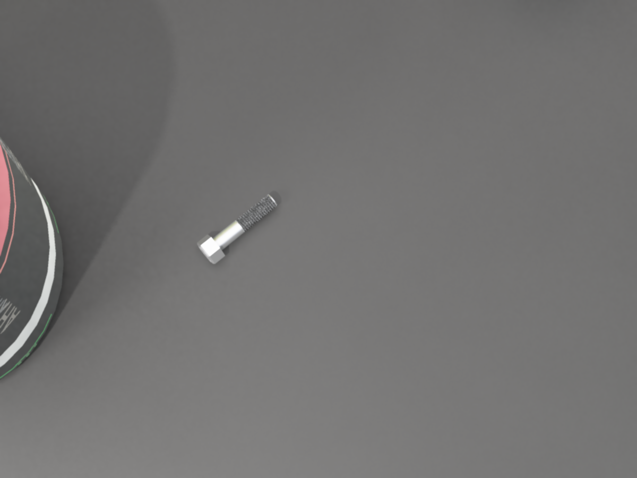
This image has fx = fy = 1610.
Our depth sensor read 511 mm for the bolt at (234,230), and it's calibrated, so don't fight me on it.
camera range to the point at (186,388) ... 507 mm
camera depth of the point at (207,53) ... 529 mm
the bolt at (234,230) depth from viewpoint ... 511 mm
